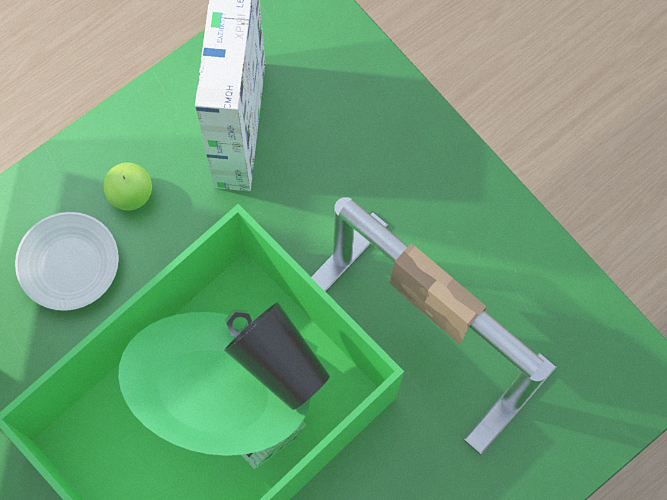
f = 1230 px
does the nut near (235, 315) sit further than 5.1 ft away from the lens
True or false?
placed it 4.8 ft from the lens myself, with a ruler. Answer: false
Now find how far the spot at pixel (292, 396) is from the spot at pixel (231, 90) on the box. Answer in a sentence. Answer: The spot at pixel (231, 90) on the box and the spot at pixel (292, 396) are 1.1 ft apart.
